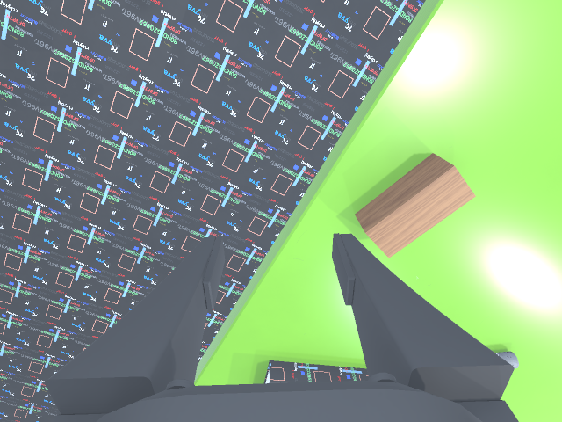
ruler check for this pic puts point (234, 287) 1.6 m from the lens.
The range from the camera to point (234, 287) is 1.6 m.
